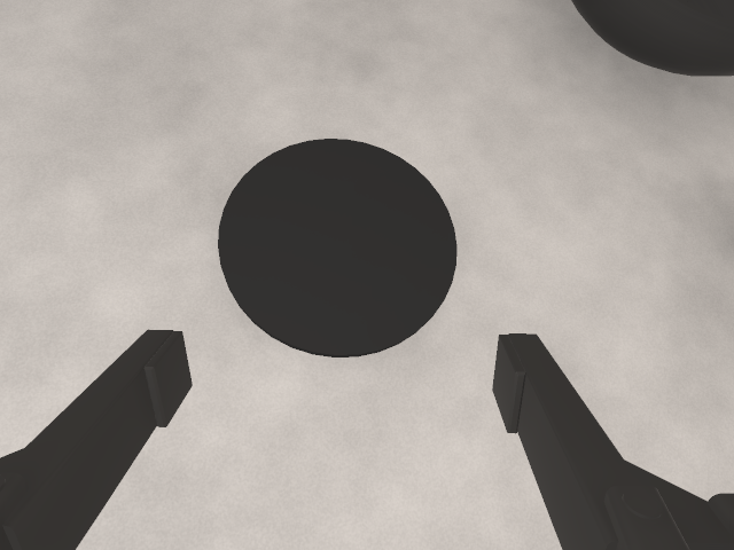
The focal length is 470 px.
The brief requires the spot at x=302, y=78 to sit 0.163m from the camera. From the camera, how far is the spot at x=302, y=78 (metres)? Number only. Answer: 0.202
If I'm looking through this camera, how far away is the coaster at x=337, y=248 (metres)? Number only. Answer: 0.171
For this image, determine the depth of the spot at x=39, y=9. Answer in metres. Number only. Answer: 0.196
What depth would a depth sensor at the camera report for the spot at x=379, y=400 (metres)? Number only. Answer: 0.156
